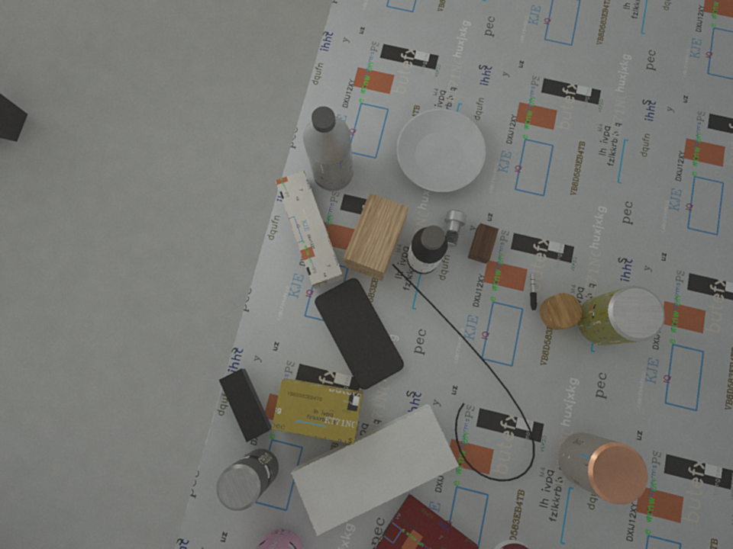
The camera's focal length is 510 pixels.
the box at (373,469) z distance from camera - 695 mm
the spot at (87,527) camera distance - 1485 mm
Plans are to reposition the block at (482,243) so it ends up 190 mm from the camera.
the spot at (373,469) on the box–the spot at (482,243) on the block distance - 362 mm
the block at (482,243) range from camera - 770 mm
